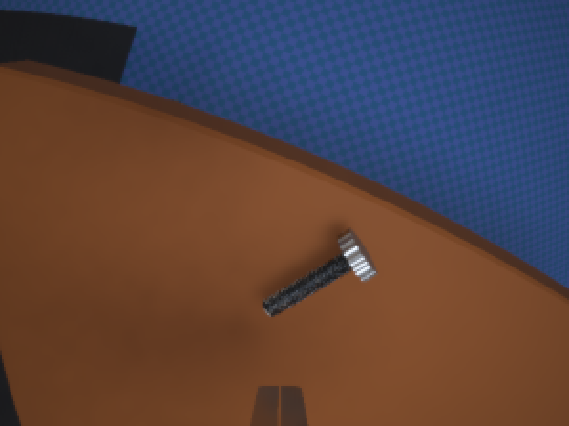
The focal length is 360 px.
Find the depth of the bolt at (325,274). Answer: 12.4 centimetres.
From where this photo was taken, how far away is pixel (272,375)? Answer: 16.3 centimetres.
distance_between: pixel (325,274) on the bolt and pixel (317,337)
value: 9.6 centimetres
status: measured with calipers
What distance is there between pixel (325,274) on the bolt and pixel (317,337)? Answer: 9.6 centimetres.
